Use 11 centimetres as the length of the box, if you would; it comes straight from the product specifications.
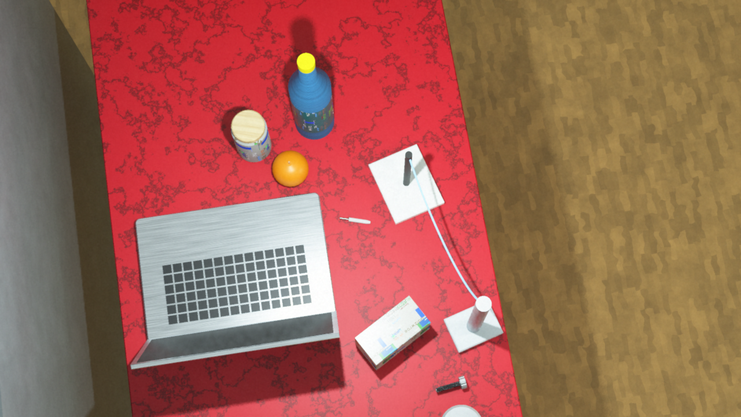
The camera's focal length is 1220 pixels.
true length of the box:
11 centimetres
